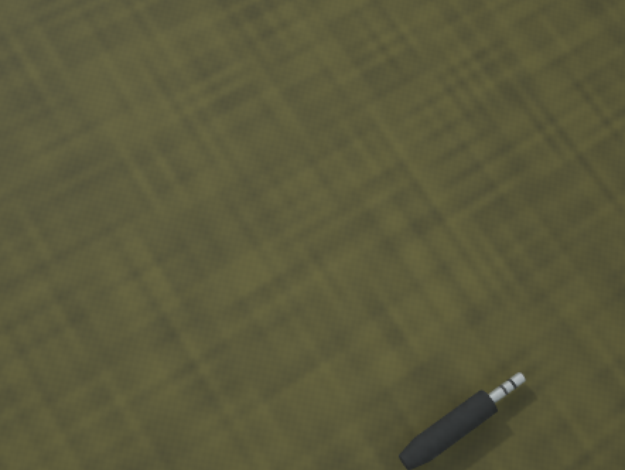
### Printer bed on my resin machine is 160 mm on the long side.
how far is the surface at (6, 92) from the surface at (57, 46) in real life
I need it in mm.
23 mm

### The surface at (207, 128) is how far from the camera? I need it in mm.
233 mm

